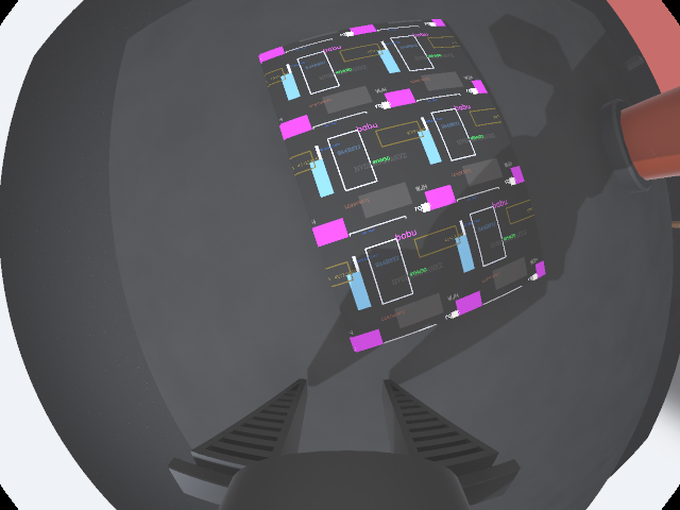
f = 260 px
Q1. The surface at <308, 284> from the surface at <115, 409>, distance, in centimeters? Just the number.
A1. 222.9

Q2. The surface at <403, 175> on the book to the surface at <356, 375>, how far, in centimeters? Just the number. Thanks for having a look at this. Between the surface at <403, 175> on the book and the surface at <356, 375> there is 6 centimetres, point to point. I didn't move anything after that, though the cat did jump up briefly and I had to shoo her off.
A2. 6

